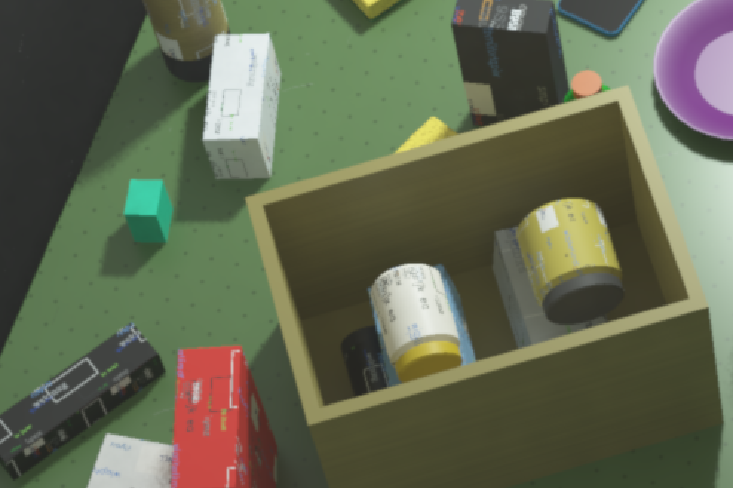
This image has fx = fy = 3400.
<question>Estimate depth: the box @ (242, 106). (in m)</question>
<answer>3.47 metres.</answer>
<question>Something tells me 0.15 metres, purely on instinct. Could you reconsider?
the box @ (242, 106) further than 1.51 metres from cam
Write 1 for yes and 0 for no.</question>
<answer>1</answer>
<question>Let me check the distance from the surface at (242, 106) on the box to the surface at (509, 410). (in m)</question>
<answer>0.5 metres.</answer>
